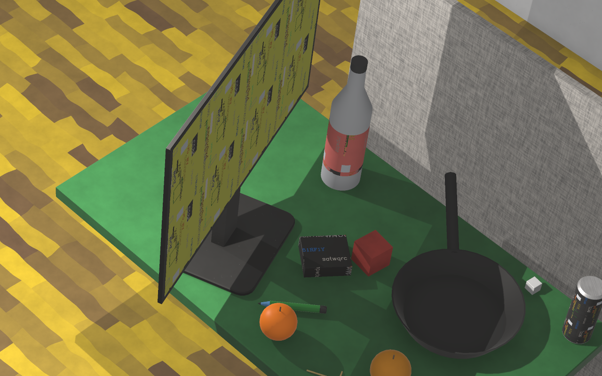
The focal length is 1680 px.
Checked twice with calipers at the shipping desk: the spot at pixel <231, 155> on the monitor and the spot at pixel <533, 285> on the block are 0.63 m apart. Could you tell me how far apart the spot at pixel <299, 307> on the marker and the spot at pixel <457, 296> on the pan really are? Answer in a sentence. It comes to 0.29 m.
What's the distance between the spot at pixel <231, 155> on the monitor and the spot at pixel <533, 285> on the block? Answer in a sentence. I'll go with the given 0.63 m.
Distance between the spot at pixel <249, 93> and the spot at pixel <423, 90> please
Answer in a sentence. I get 0.91 m.
